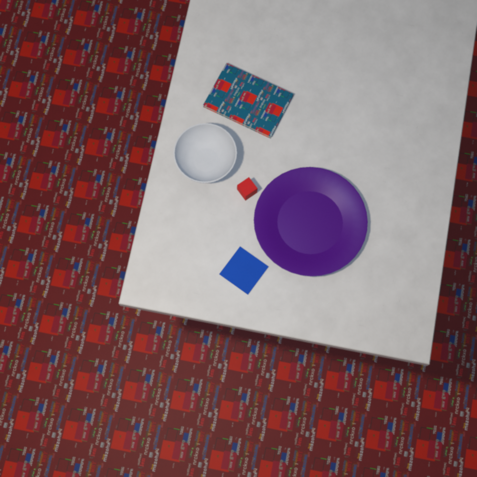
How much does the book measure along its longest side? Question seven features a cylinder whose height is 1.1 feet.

0.6 feet end to end.

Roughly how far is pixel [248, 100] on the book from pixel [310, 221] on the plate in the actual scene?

Estimated: 1.1 feet.

